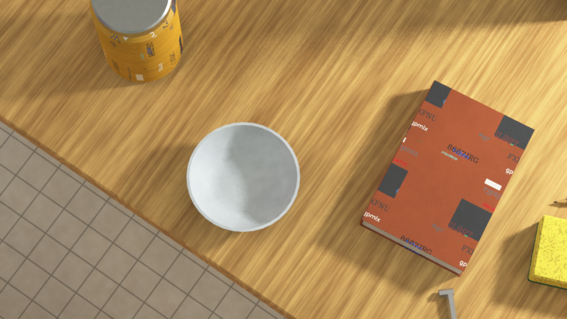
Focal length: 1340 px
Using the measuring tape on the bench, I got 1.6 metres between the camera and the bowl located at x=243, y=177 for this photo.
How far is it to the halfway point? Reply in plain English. That would be 0.8 metres.
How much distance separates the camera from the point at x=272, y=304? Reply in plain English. It's 1.56 metres away.
